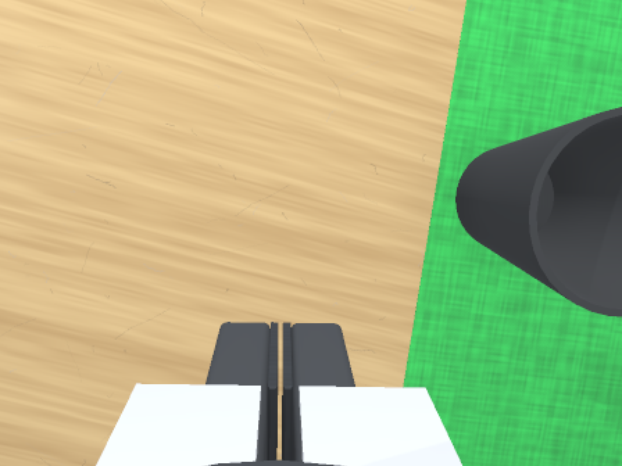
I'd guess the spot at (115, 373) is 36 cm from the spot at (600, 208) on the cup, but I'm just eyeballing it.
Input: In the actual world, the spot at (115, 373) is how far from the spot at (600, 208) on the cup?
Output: 25.9 cm
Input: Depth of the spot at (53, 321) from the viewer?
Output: 30.5 cm
